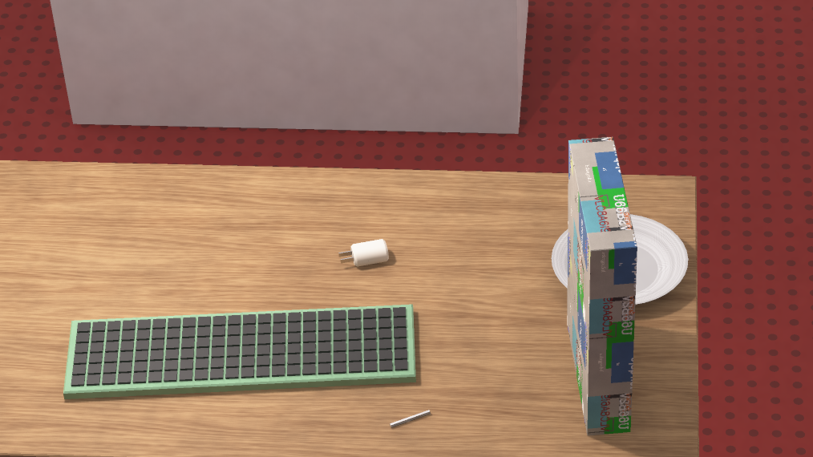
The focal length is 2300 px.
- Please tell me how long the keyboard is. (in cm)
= 43
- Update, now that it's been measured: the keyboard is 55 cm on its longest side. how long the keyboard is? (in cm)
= 55
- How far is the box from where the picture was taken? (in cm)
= 330
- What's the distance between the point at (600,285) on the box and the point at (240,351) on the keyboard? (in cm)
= 66
